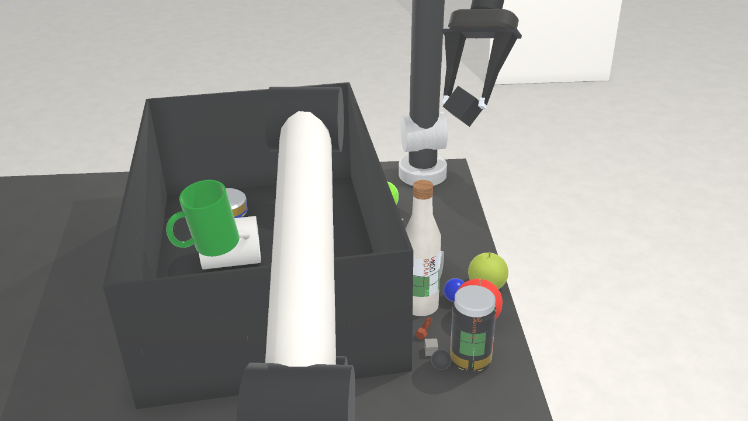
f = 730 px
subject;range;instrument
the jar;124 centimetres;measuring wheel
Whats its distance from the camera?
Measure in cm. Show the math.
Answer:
Depth ≈ 124.0 cm (given)
Answer: 124.0 cm
